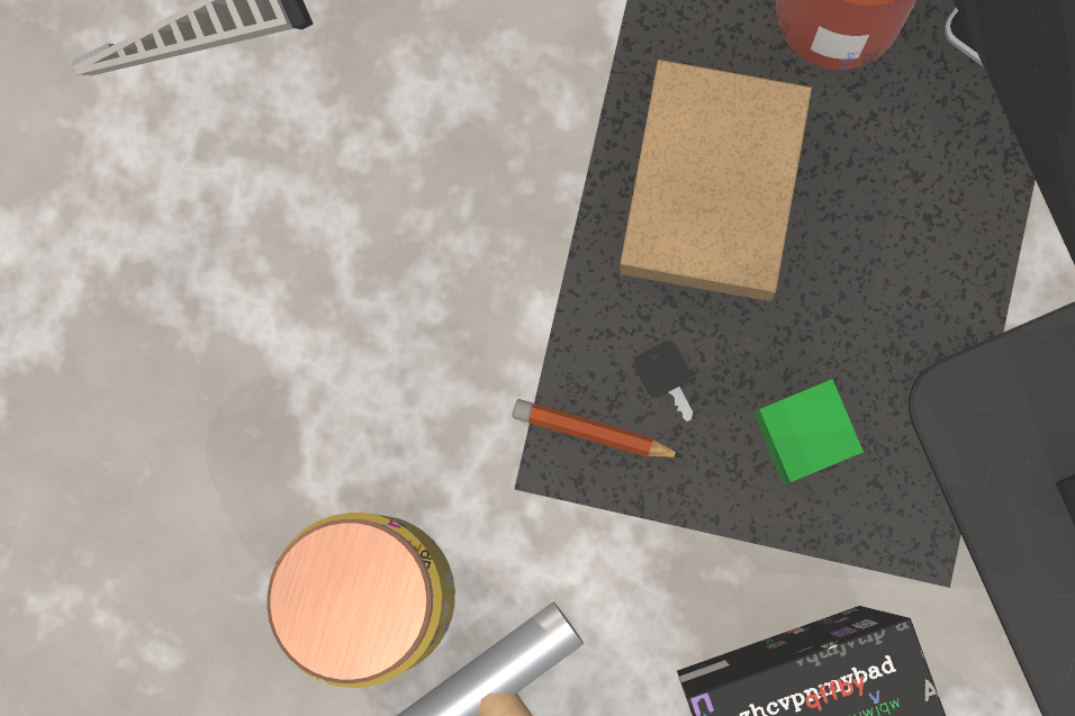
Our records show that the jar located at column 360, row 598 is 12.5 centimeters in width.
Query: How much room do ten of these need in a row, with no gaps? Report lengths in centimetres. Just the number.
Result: 125
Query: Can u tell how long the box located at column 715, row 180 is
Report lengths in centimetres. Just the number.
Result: 15
